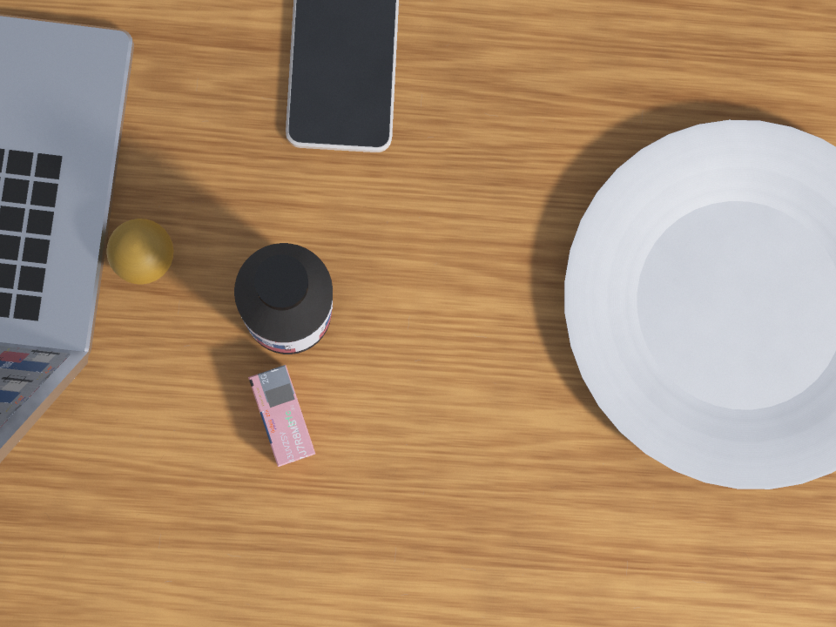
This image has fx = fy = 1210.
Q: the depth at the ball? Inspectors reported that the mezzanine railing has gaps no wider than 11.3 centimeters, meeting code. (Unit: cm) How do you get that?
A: Physical span ≈ 4.2 cm
Opposite edges: (116, 274), (163, 228)
Span in the image = √((163 - 116)² + (274 - 228)²) = 66 px
Distance = focal length × physical span / span in the image = 1210 × 4.2 / 66 = 77.0 cm
